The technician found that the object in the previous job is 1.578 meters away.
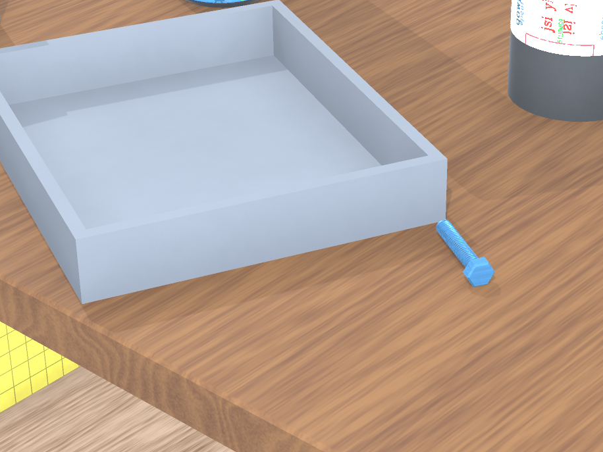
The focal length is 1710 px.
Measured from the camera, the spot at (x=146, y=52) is 0.994 meters away.
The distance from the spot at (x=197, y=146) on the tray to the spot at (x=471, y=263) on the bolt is 0.195 meters.
